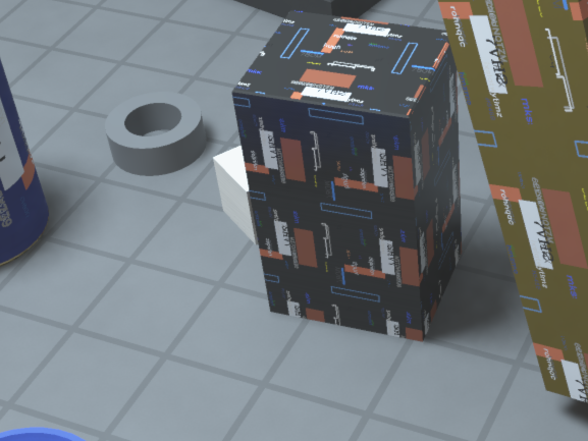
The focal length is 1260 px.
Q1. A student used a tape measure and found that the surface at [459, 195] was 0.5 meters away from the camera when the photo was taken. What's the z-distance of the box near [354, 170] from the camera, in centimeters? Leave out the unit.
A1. 44.1

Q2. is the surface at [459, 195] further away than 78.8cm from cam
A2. no

